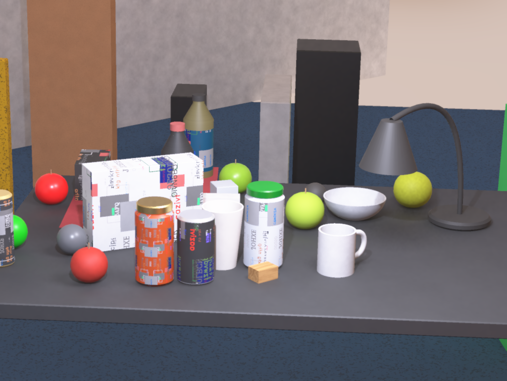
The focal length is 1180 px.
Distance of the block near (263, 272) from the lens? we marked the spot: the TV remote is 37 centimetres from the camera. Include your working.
Actual span ~ 5.5 cm
Edge pixels: (248, 276), (278, 268)
Span in the image = sqrt((278 - 248)**2 + (276 - 268)**2) = 31 px
Distance = focal length * actual span / span in the image = 1180 * 5.5 / 31 = 209.4 cm
